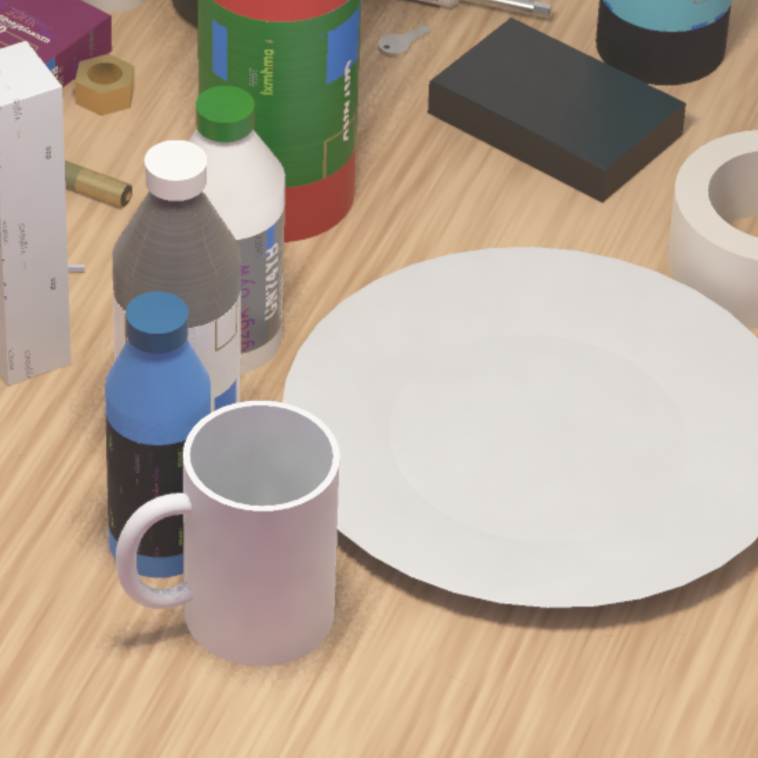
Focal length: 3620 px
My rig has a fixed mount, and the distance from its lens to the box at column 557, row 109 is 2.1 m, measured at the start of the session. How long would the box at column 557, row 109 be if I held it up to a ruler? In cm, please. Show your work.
Distance = 210.0 cm (your figure)
Opposite edges: (457, 59), (654, 158)
Span in pixels = sqrt((654 - 457)^2 + (158 - 59)^2) = 220 px
Real span = distance * span in pixels / focal length = 210.0 * 220 / 3620 = 12.8 cm
